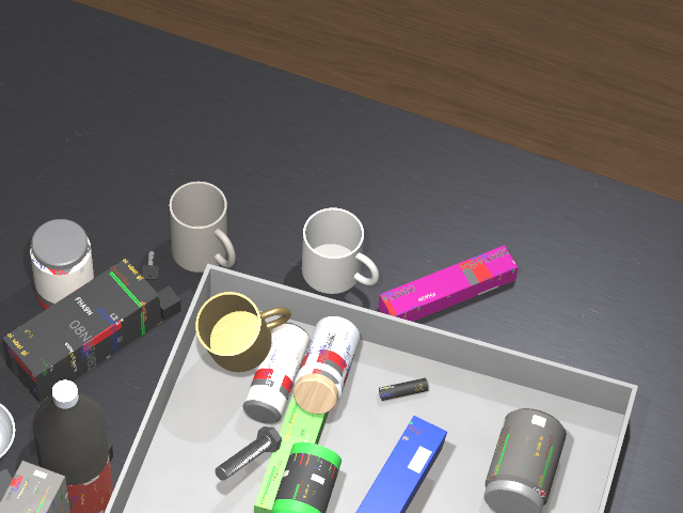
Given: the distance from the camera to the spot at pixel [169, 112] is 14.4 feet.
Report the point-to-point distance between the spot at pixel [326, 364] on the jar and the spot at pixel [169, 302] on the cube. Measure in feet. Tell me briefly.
Straight line: 1.2 feet.
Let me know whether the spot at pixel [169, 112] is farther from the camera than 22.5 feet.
no
